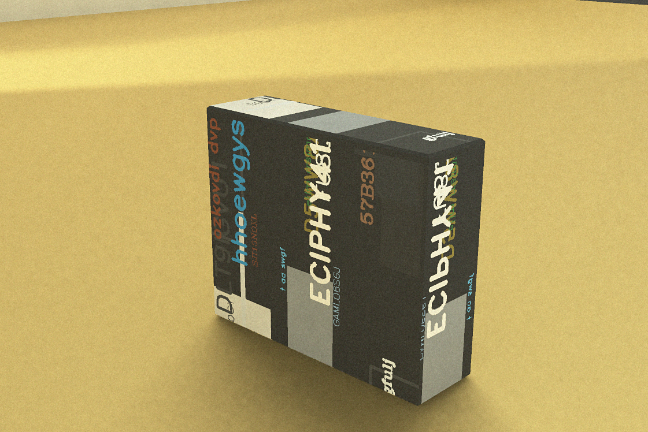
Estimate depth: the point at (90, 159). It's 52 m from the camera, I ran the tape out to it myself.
52 m can't be right. It looks like about 51.8 centimeters.
